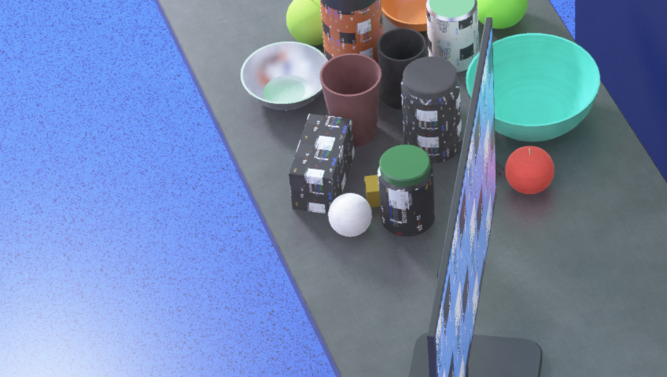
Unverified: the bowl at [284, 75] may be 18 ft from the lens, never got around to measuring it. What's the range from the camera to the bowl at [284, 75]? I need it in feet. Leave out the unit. 12.7
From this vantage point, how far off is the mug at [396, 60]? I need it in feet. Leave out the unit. 12.3
